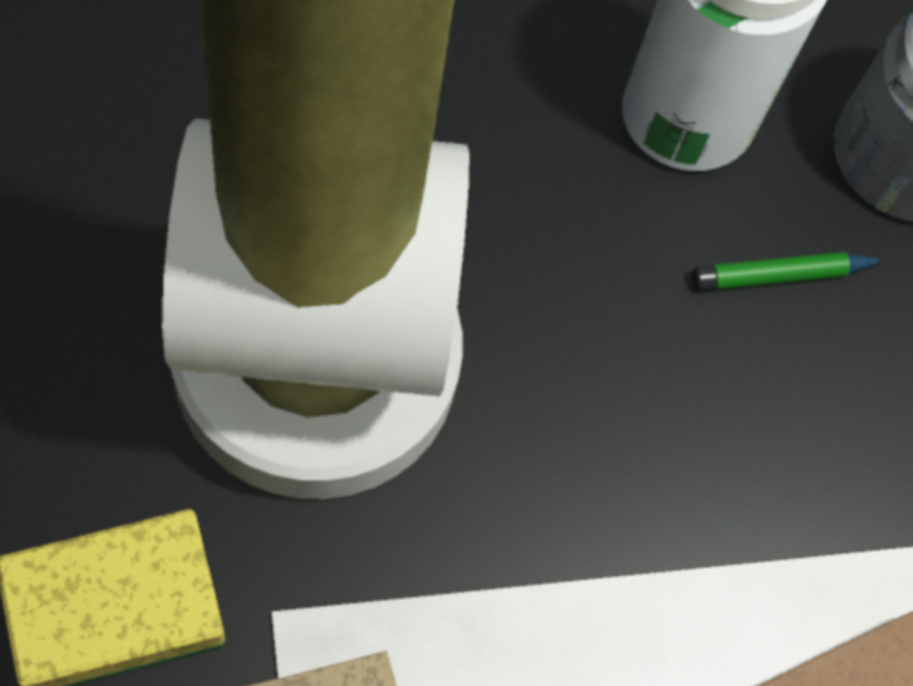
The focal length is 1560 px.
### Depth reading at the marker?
28.4 in

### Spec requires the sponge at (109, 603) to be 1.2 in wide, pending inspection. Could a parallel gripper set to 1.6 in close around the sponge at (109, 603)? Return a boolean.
False

